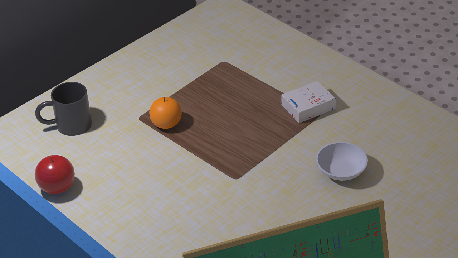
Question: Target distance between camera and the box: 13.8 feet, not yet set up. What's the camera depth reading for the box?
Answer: Around 6.6 feet.

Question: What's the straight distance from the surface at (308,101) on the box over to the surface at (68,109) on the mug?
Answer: About 1.6 feet, straight-line.

